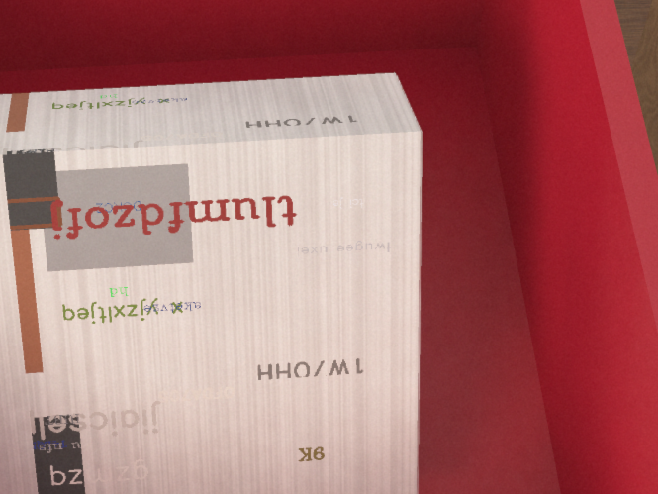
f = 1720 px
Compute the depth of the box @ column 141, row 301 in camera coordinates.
0.611 meters
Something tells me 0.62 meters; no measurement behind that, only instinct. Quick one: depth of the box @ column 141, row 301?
0.611 meters
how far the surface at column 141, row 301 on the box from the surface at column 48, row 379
0.046 meters
